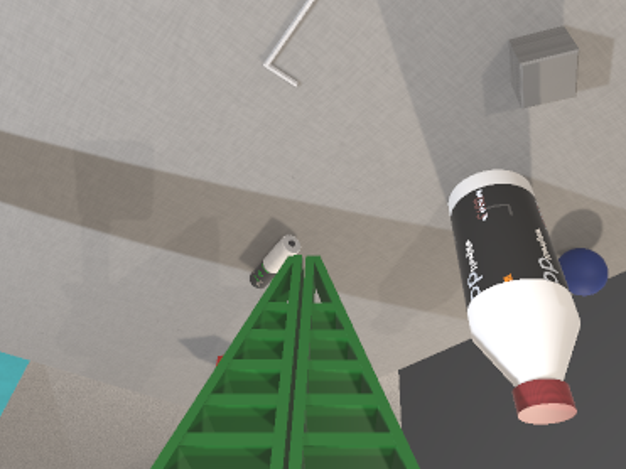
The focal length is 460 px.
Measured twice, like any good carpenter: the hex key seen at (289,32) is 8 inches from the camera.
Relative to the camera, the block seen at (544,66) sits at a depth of 7 inches.
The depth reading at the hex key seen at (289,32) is 8 inches.
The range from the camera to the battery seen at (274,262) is 12 inches.
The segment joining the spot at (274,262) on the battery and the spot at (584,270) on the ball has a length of 8 inches.
